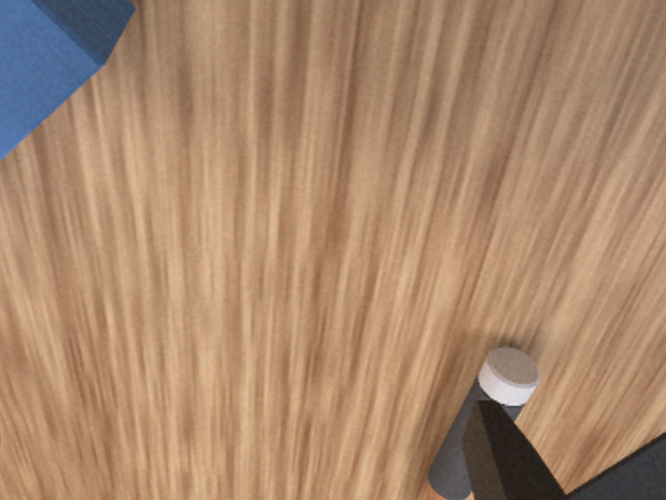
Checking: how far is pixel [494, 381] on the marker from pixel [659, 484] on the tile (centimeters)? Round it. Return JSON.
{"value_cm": 13}
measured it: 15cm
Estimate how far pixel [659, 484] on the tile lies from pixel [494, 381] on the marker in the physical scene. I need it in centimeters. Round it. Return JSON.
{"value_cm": 15}
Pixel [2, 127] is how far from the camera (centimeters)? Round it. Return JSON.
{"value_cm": 16}
